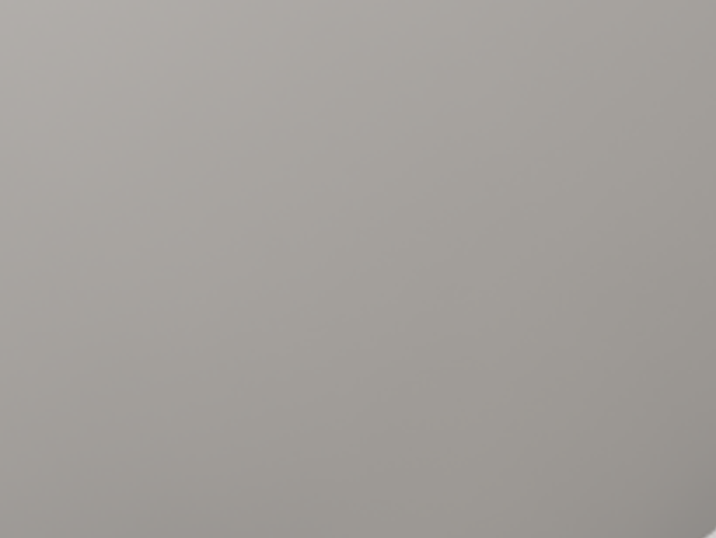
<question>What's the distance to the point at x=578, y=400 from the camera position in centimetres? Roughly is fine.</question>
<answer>About 19 centimetres.</answer>
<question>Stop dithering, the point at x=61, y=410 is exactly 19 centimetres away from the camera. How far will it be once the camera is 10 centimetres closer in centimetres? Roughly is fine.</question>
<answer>9 centimetres.</answer>
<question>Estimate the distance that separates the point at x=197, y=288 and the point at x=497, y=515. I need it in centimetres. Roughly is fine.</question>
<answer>About 5 centimetres.</answer>
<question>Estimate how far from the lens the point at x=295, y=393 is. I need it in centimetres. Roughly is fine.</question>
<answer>About 19 centimetres.</answer>
